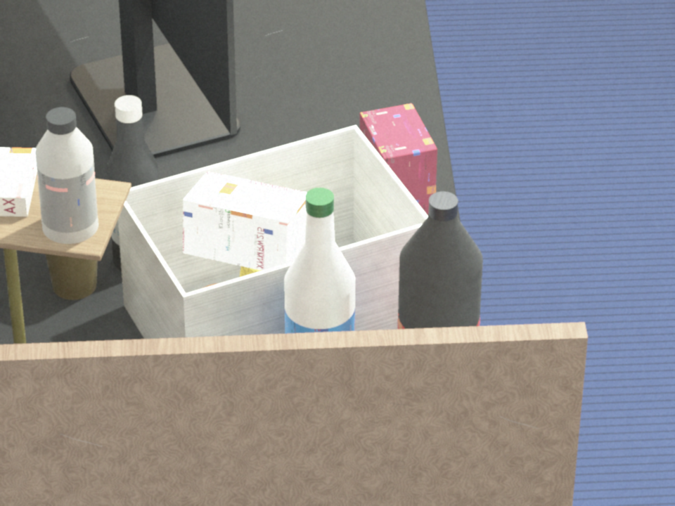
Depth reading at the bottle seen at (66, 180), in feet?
8.2
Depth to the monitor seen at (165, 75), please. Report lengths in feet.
10.5
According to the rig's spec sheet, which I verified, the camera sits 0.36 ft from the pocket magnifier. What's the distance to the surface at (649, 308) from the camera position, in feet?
13.7
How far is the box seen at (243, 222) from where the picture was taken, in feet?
8.8
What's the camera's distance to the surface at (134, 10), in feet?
10
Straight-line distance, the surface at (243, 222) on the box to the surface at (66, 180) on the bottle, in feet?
0.9
